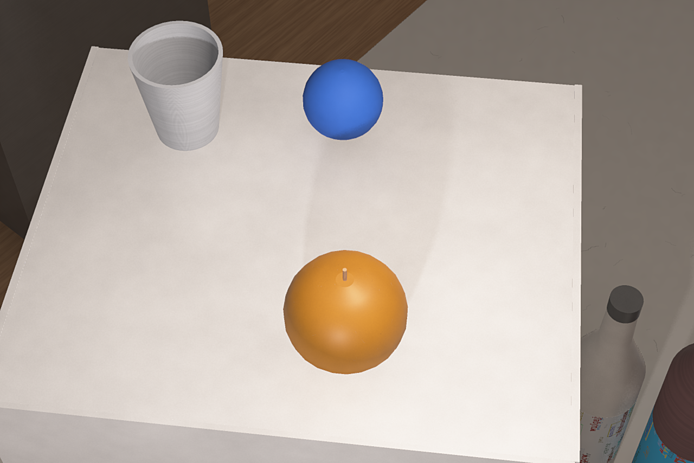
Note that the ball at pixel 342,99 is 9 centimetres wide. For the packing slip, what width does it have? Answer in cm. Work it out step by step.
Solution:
True size = 9.0 cm, as given
So the width is 9.0 cm.
